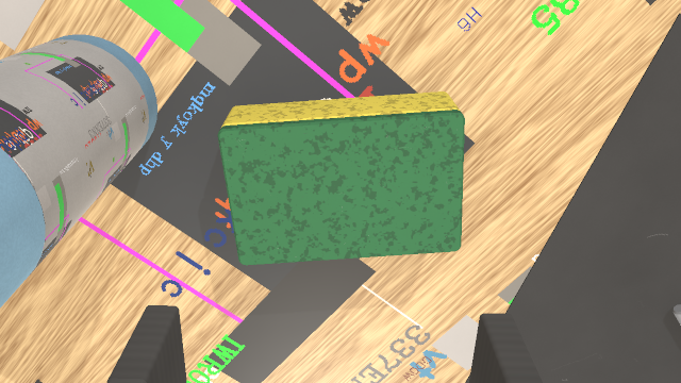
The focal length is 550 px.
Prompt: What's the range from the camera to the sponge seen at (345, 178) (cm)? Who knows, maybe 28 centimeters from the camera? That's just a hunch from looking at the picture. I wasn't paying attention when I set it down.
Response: 26

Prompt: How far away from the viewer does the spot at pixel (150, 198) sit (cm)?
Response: 30

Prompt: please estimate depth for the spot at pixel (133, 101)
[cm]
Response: 25

